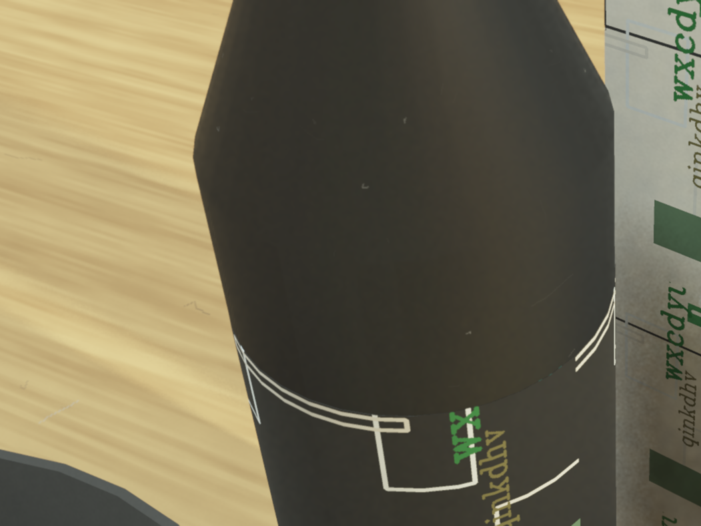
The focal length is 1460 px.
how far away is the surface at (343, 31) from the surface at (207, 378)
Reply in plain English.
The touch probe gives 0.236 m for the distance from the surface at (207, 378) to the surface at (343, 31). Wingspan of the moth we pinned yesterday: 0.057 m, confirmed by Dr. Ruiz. Using the given value, 0.236 m.
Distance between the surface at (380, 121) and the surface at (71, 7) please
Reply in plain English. Straight line: 0.418 m.
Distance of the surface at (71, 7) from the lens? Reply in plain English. That's 0.587 m.
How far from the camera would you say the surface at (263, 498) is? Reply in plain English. 0.379 m.
